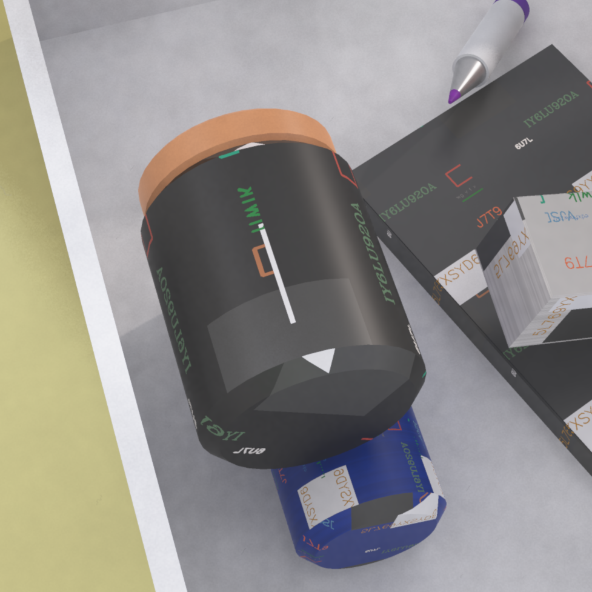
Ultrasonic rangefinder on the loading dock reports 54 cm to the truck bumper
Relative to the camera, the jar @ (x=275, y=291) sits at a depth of 52.1 cm.
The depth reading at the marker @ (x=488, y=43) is 70.7 cm.
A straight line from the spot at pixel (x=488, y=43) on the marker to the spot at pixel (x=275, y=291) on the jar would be 23.8 cm long.
